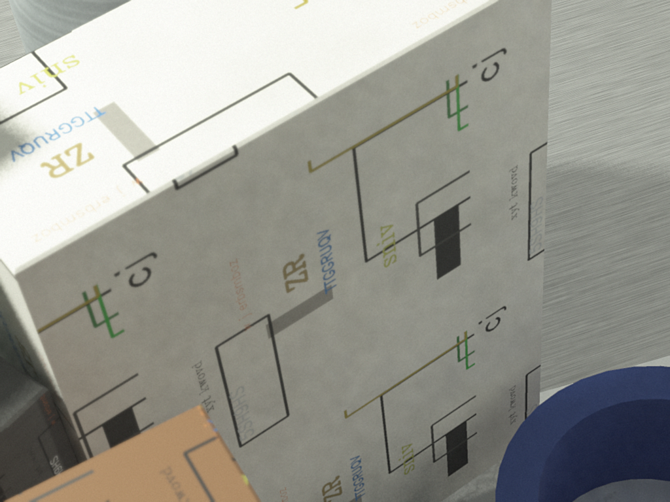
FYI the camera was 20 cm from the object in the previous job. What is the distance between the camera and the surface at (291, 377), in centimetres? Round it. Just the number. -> 40
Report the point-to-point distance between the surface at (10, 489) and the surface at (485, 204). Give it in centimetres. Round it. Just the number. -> 15
